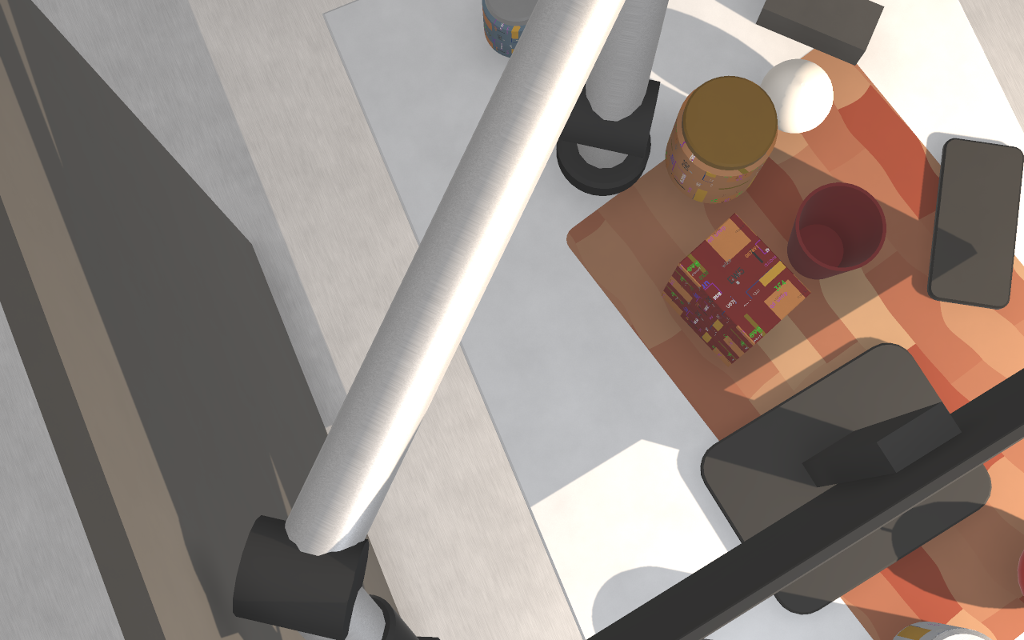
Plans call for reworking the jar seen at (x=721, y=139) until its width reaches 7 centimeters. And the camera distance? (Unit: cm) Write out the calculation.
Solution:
True size ≈ 8.3 cm
Opposite edges: (677, 117), (765, 161)
Size in the image = √((765 - 677)² + (161 - 117)²) = 98 px
Focal length ≈ 1430 px
Distance = focal length · true size / size in the image = 1430 · 8.3 / 98 = 121.1 cm
